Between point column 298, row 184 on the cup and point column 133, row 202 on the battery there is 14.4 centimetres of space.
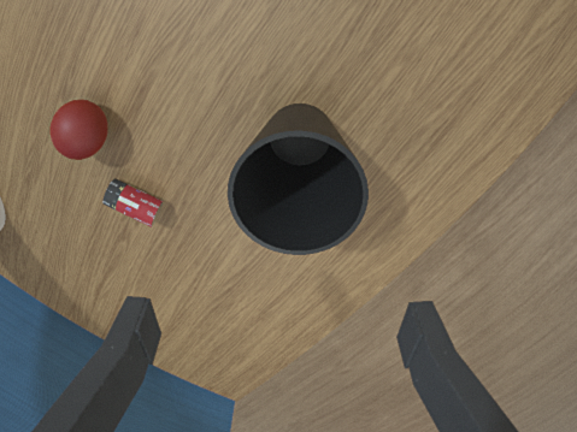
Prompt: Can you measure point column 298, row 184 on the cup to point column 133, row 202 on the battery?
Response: 14.4 centimetres

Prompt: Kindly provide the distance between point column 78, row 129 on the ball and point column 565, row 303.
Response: around 174.2 centimetres

